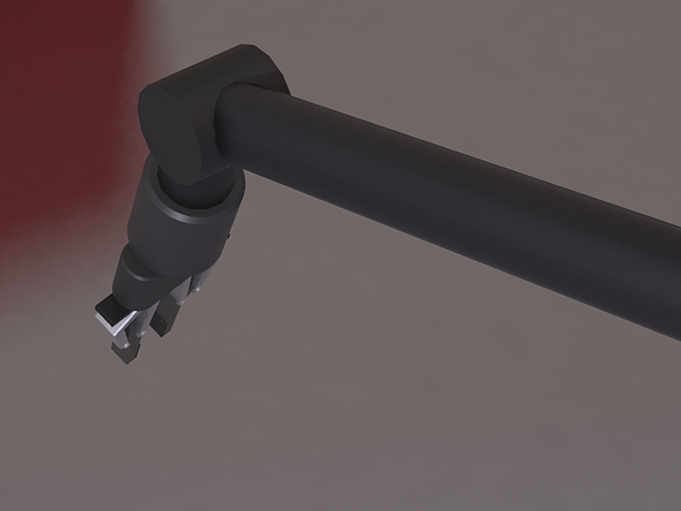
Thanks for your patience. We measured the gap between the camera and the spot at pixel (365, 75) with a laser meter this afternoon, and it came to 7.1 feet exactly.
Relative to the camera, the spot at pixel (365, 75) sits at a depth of 7.1 feet.
